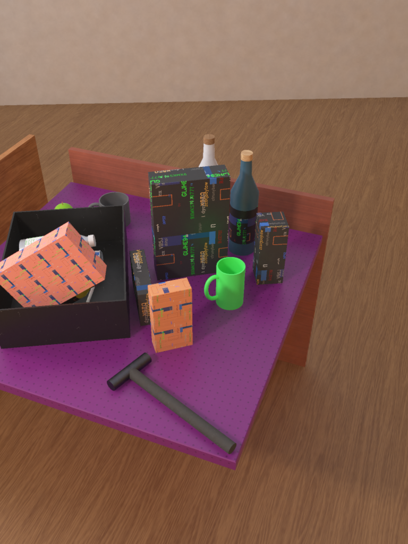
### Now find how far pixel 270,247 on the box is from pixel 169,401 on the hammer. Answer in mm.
478 millimeters

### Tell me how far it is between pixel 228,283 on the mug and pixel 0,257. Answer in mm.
670 millimeters

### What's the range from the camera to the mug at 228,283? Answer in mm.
1381 millimeters

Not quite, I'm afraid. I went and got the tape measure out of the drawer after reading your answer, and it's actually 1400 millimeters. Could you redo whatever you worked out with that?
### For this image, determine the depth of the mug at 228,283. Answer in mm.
1400 millimeters

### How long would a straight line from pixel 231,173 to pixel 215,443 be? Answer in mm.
2280 millimeters

